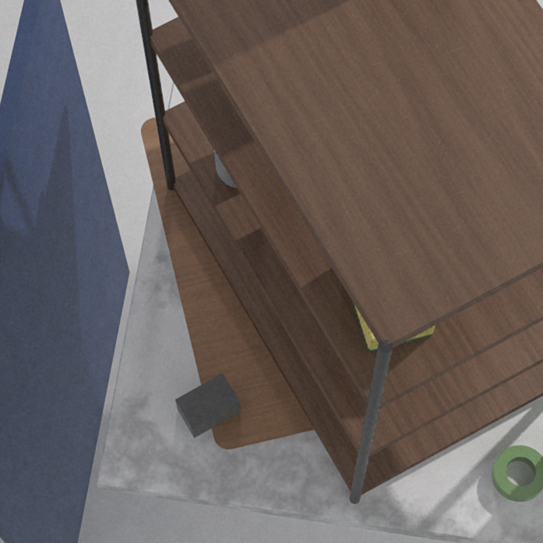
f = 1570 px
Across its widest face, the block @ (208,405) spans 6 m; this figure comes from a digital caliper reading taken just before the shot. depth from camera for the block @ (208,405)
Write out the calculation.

6 m can't be right, so I'll go by the picture.
Physical span ≈ 6.2 cm
Endpoints: (183, 419), (233, 391)
Span in the image = √((233 - 183)² + (419 - 391)²) = 57 px
Distance from the camera = focal length · physical span / span in the image = 1570 · 6.2 / 57 = 170.8 cm
